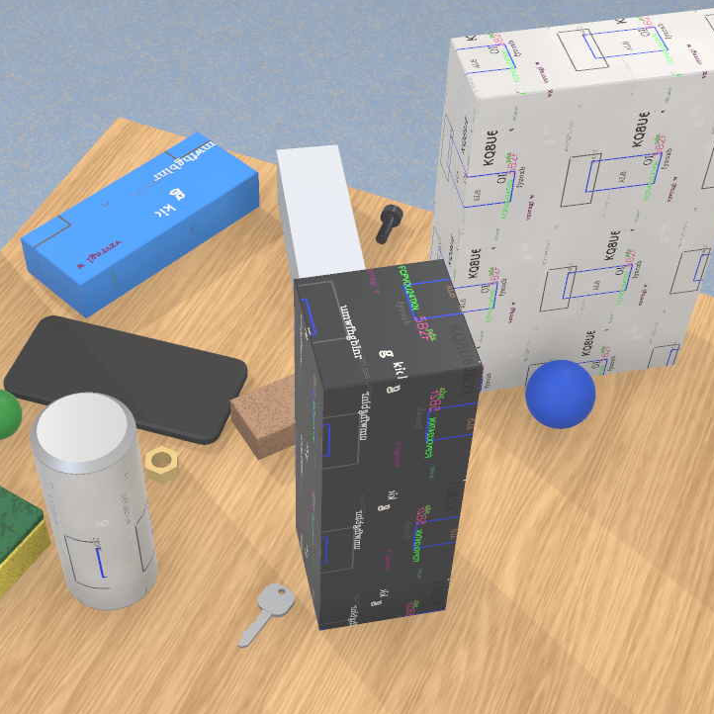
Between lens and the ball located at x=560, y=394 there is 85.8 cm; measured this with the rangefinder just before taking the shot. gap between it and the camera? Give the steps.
Distance from the camera = 85.8 cm (given)
Answer: 85.8 cm
